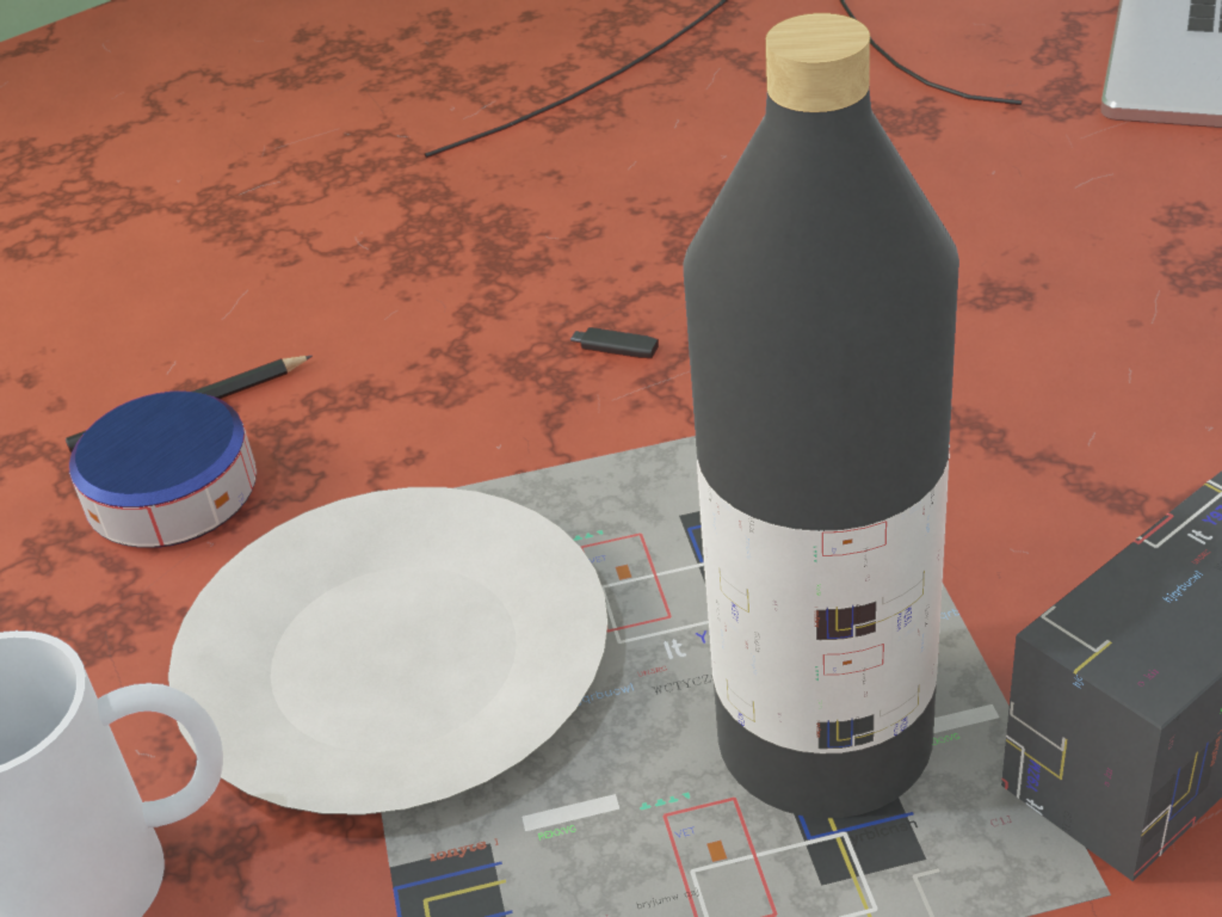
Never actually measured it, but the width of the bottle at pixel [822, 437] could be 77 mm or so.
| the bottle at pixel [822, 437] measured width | 85 mm |
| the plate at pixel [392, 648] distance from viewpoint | 747 mm |
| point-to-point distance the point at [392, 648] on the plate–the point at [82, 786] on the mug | 172 mm |
